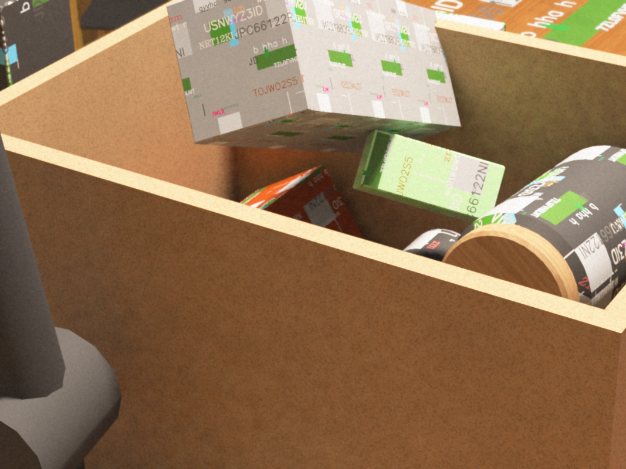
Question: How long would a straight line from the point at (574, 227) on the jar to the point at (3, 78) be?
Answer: 0.438 m

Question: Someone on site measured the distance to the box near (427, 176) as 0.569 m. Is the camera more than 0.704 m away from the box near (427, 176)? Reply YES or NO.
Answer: NO

